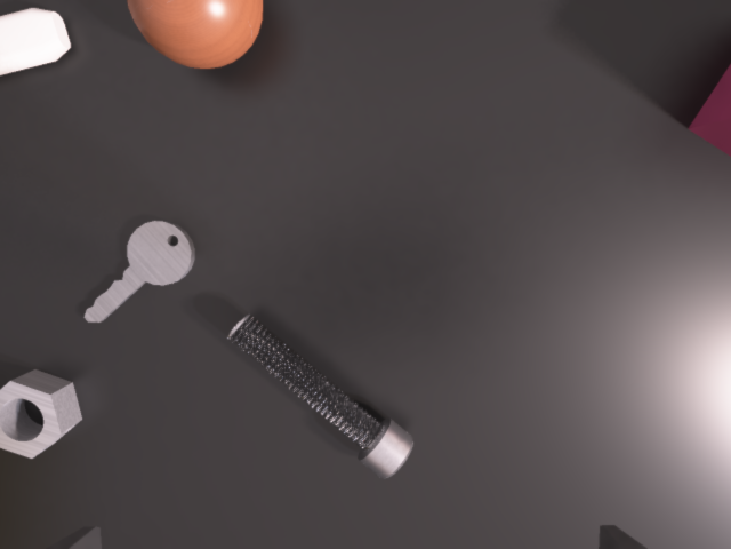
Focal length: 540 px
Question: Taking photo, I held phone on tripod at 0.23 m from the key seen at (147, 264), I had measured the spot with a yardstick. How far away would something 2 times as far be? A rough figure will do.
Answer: Going by the figure you gave, it's 0.46 m.

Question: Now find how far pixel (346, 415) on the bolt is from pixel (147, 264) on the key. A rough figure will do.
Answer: Straight line: 0.1 m.

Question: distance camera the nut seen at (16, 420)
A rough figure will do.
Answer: The camera is 0.24 m from the nut seen at (16, 420).

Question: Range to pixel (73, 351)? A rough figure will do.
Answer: It's 0.24 m away.

